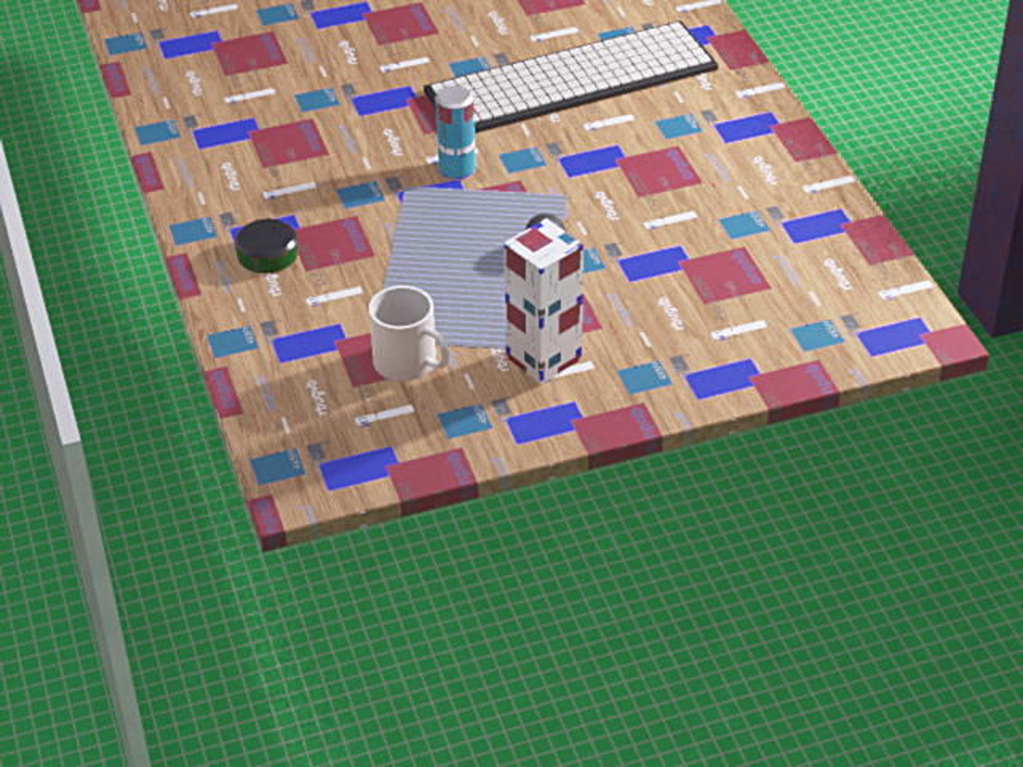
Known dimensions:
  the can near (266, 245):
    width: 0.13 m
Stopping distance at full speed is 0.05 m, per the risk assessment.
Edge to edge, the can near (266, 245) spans 0.13 m.
